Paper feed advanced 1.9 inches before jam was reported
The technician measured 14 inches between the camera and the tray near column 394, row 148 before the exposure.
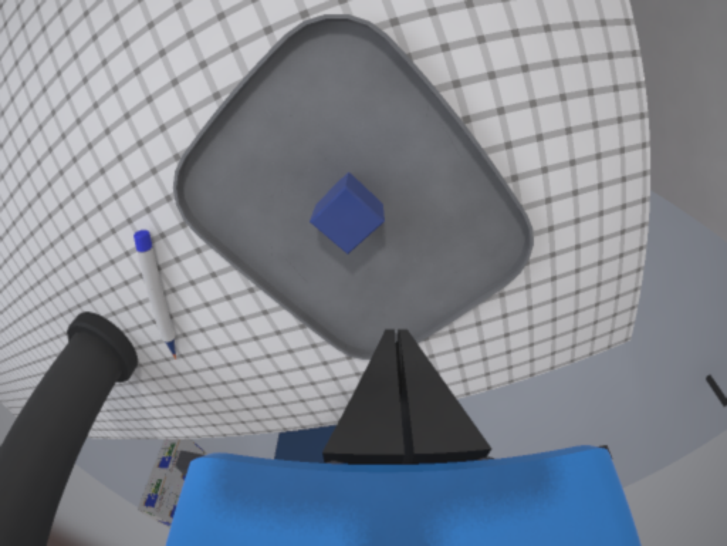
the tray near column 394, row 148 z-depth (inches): 14
